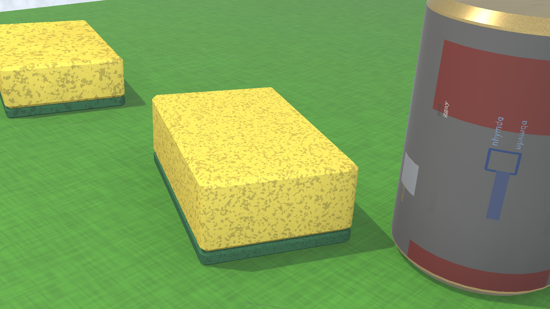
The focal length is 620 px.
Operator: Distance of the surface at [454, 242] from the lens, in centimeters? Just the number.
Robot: 23.8
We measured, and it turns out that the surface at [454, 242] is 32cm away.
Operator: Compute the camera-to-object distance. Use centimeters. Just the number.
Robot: 32
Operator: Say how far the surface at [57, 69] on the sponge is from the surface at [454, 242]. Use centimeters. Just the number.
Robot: 35.6
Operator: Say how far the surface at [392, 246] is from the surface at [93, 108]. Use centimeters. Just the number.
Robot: 30.4
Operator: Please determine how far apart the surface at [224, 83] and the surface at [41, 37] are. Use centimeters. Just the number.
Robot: 18
